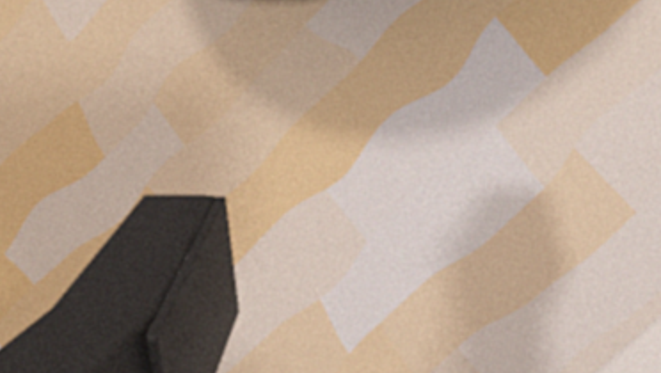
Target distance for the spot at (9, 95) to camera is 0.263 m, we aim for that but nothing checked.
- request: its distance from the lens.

0.258 m

